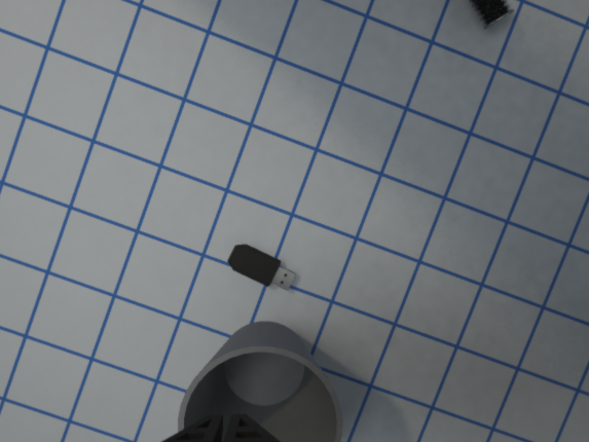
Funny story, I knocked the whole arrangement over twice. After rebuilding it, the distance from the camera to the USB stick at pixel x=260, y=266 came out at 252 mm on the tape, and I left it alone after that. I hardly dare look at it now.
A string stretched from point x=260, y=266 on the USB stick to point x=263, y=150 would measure 57 mm.
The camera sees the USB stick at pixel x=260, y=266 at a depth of 252 mm.
